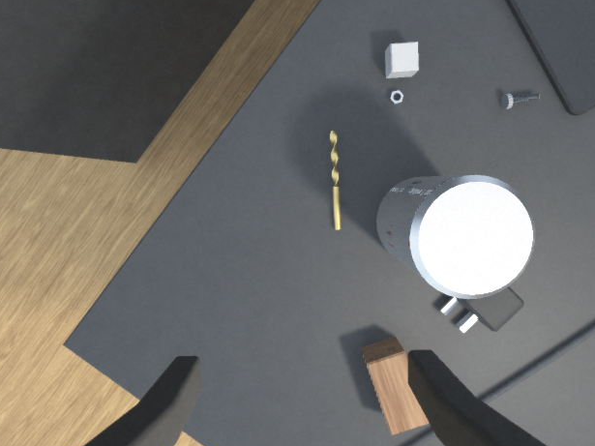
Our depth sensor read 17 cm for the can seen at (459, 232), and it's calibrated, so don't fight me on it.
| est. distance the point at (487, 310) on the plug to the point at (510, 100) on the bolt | 12.1 cm |
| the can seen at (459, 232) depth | 17 cm |
